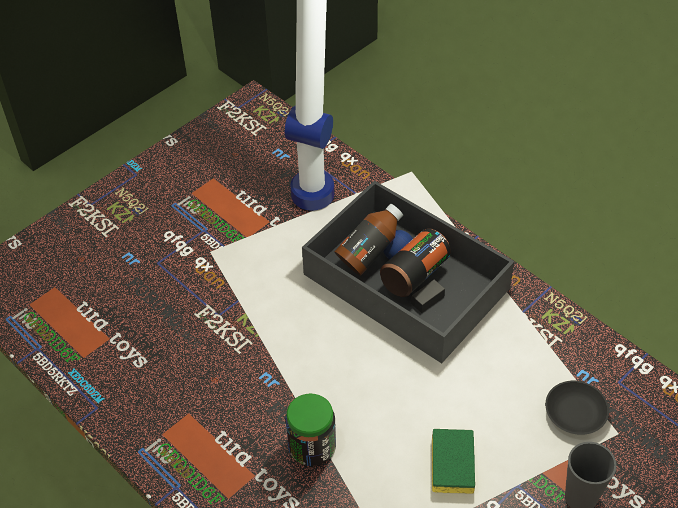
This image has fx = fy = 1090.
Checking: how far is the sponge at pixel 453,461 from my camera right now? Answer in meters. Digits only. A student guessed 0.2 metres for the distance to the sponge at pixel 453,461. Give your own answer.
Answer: 1.65
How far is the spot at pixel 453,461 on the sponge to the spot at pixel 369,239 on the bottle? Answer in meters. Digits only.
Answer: 0.41
